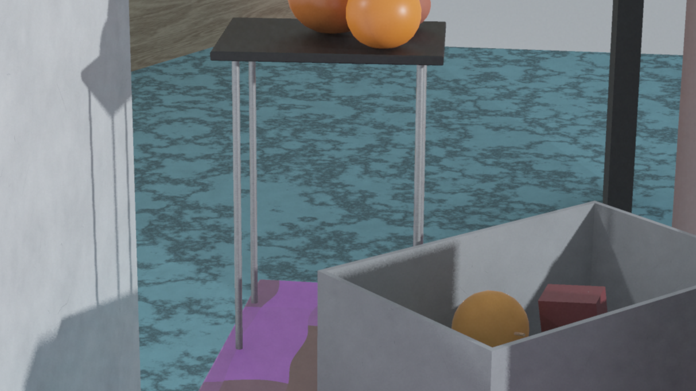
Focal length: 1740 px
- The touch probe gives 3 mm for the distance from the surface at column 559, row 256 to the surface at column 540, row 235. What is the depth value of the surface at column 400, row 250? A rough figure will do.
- 138 centimeters
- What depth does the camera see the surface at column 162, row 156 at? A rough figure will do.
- 464 centimeters
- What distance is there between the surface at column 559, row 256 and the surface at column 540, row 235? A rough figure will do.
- I think there's been a mix-up: it looks like 3 centimeters, not 3 mm.
